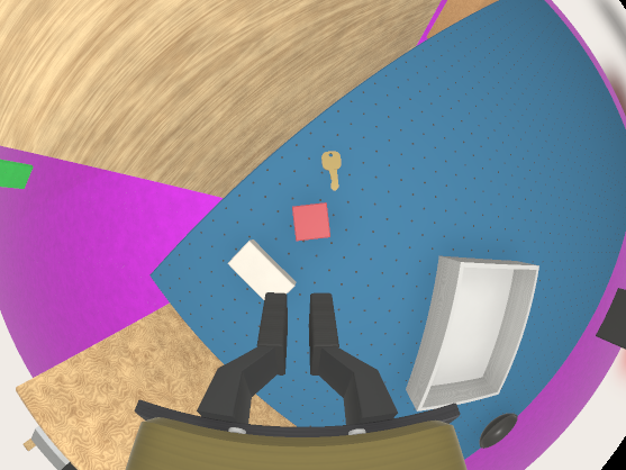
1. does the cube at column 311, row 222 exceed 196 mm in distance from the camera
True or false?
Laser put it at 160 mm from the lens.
False
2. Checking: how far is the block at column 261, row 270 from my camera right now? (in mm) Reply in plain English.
That's 172 mm.
